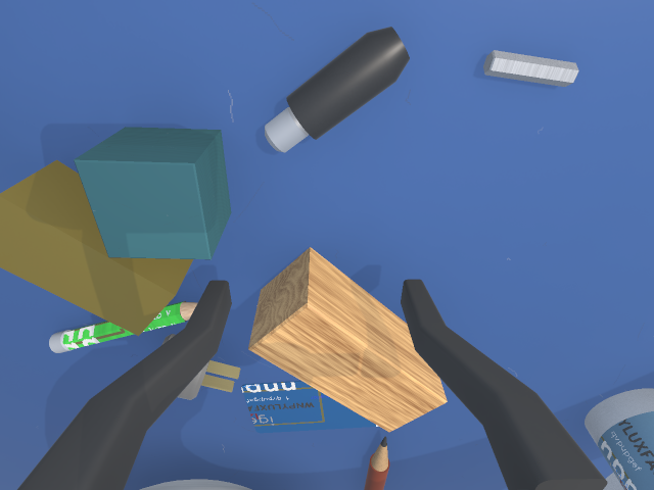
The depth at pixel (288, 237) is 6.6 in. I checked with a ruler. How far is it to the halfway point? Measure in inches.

3.3 in

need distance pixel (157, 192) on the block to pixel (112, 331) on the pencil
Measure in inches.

about 4.2 in

